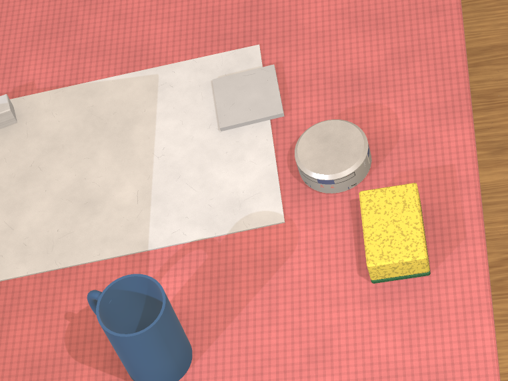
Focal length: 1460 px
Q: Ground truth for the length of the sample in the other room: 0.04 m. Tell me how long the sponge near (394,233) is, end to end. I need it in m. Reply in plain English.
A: It's about 0.1 m long.
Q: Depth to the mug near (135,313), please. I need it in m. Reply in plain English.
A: Looks like 1.57 m.
